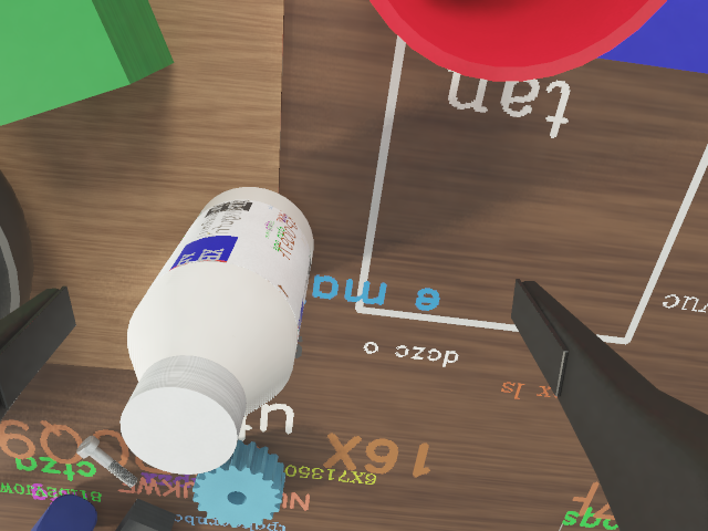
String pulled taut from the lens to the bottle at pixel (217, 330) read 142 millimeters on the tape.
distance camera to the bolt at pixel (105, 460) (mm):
273
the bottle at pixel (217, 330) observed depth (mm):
142
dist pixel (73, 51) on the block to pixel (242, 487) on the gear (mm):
201
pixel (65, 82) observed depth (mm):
156
